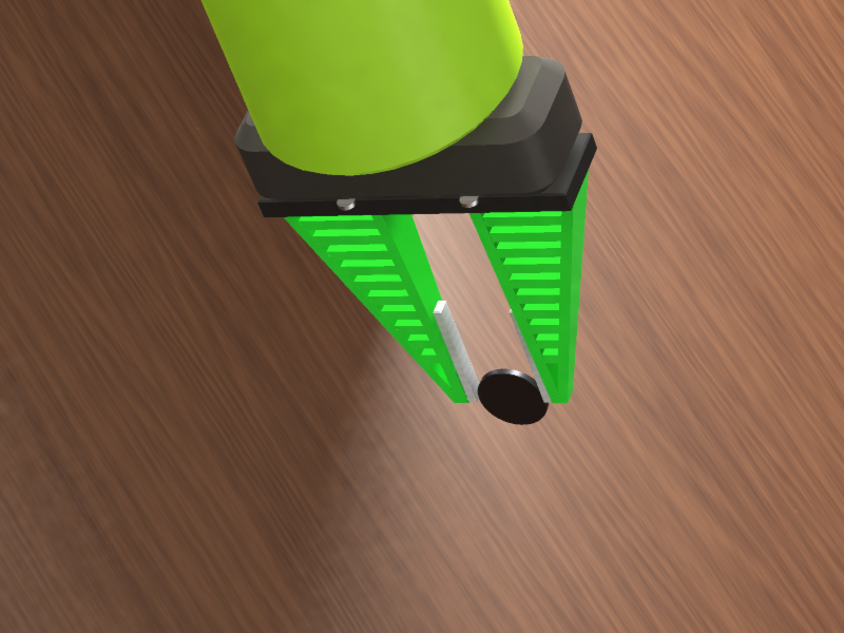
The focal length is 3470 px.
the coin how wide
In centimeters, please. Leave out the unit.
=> 1.9
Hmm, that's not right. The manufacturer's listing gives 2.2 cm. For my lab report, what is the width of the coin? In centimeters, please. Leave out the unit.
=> 2.2
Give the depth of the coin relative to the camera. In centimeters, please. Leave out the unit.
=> 106.1
